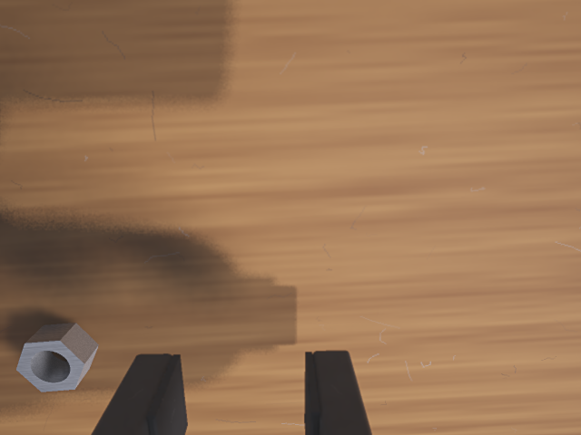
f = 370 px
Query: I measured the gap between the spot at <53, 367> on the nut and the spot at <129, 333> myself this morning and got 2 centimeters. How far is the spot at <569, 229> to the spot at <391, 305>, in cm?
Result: It comes to 5 centimeters.
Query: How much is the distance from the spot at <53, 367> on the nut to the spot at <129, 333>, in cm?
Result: 2 centimeters
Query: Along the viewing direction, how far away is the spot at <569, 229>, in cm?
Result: 9 centimeters from the camera.
